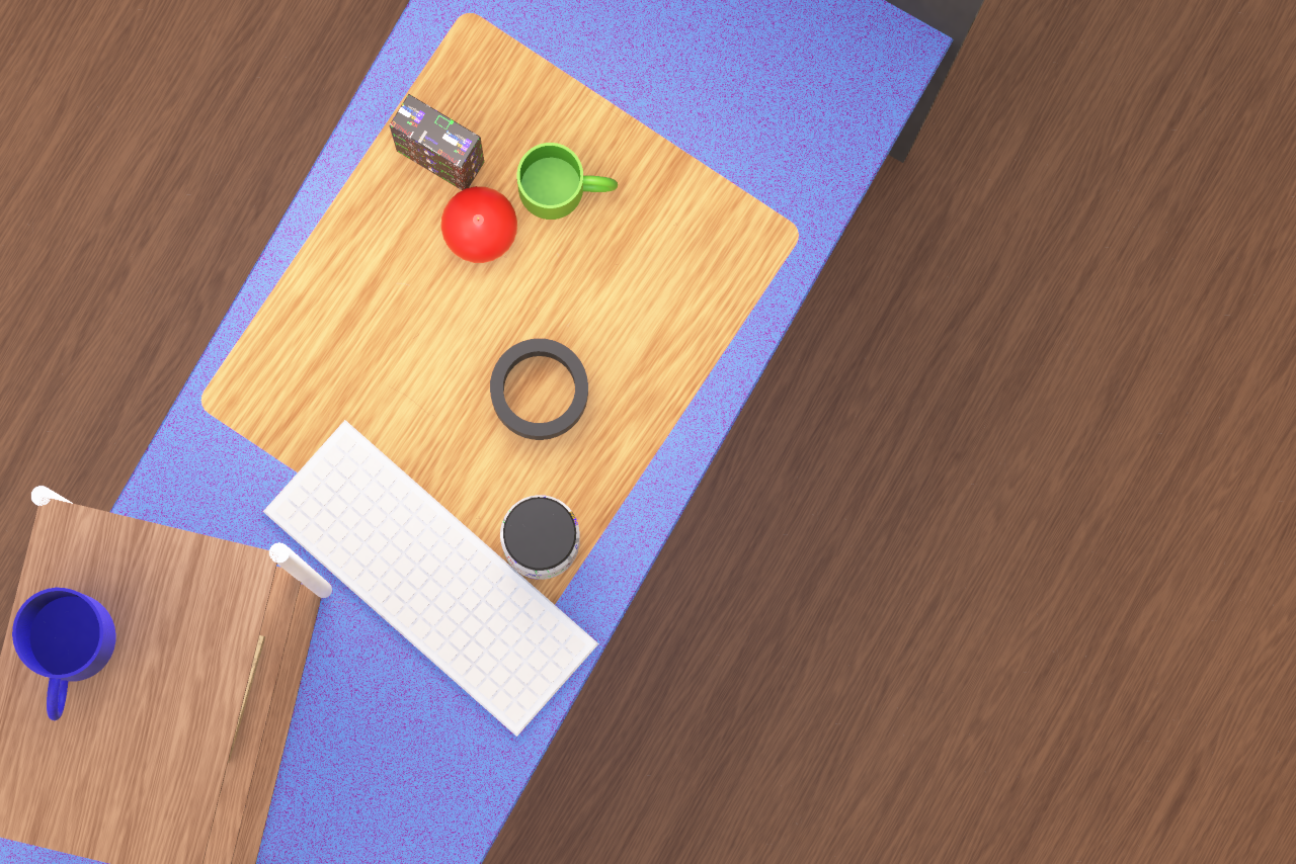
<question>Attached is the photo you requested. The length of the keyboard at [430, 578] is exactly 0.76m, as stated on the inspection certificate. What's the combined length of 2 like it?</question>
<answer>1.52m</answer>
